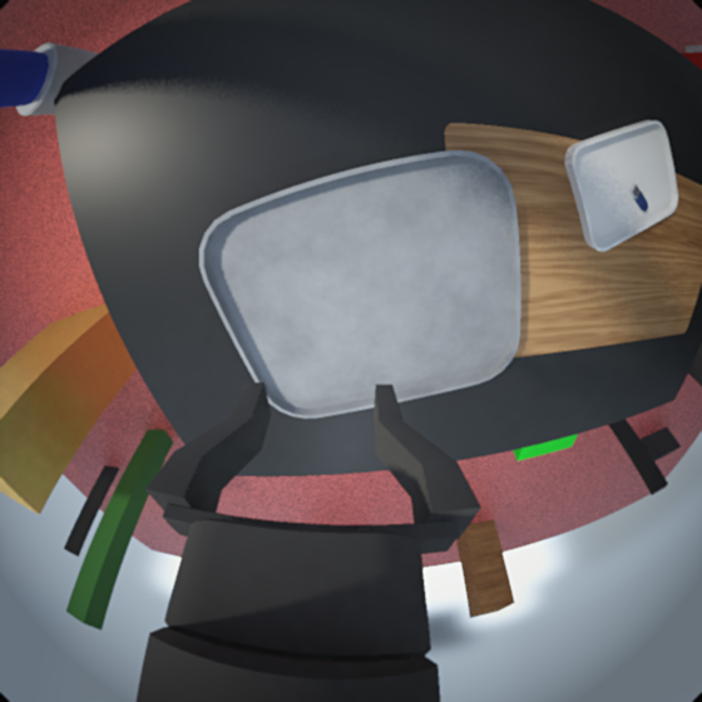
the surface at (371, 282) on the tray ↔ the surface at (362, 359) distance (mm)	82
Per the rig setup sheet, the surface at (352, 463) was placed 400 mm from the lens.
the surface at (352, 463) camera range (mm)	400
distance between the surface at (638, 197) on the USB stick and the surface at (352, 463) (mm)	478
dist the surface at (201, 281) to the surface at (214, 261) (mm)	28
